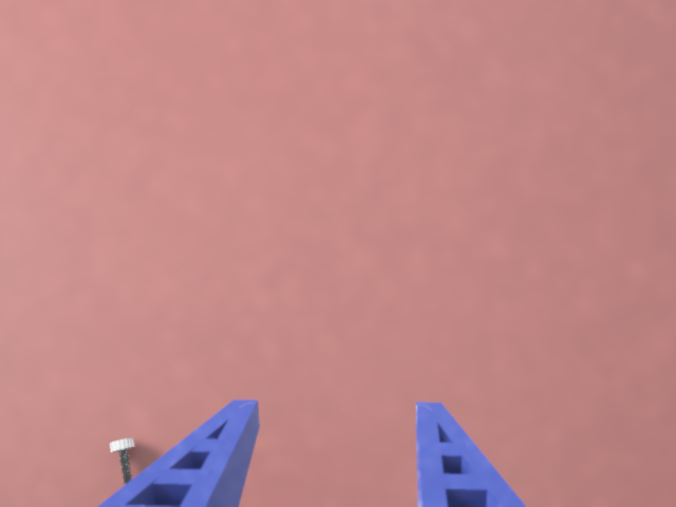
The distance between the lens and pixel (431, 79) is 11 in.
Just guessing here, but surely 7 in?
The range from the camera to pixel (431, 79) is 11 in.
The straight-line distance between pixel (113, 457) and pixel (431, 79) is 7 in.
